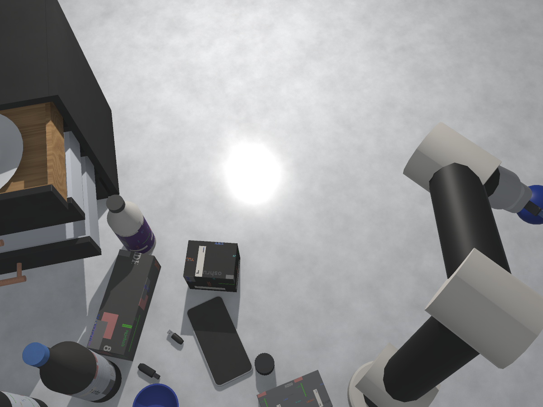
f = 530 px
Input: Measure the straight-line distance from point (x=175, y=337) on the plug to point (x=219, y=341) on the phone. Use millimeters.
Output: Going straight from point (x=175, y=337) on the plug to point (x=219, y=341) on the phone covers 83 mm.
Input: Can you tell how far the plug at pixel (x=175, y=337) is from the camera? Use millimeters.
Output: The camera depth at the plug at pixel (x=175, y=337) is 1008 mm.
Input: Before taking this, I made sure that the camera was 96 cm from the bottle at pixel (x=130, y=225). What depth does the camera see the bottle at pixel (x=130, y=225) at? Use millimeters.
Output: Seen from the camera, the bottle at pixel (x=130, y=225) lies at a depth of 960 mm.
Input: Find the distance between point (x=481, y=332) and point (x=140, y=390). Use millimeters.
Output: The straight-line distance between point (x=481, y=332) and point (x=140, y=390) is 662 mm.
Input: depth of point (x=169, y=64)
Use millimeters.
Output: Point (x=169, y=64) is at a depth of 1296 mm.
